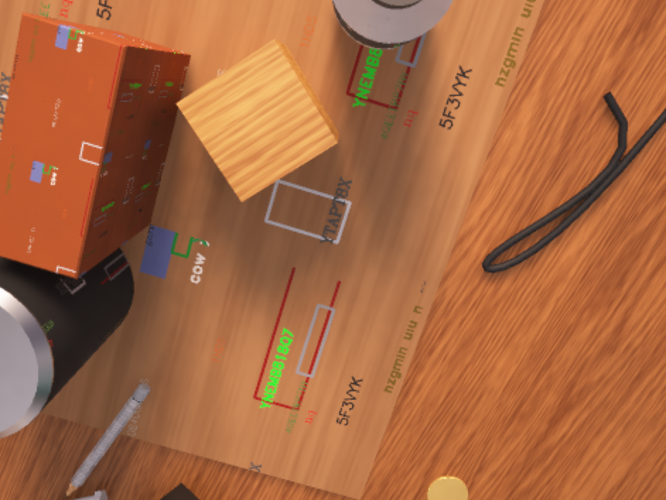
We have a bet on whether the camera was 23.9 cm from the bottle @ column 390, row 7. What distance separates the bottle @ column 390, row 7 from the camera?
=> 23.1 cm
